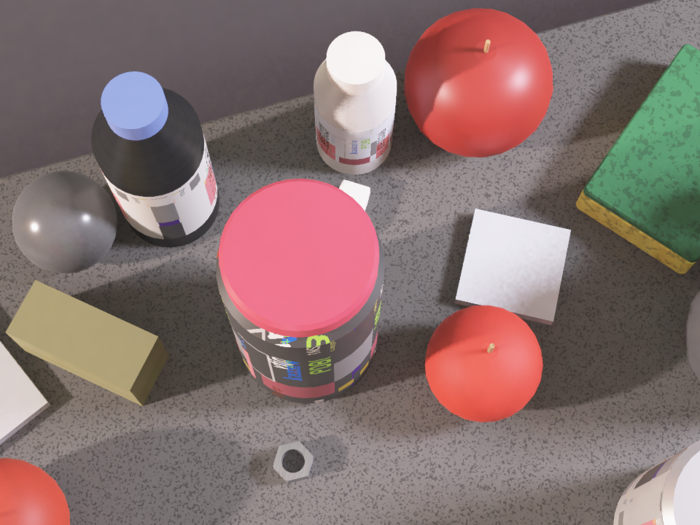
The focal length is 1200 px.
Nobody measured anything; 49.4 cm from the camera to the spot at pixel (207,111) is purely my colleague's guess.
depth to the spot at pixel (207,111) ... 126.4 cm
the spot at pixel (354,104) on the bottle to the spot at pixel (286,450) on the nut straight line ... 18.8 cm
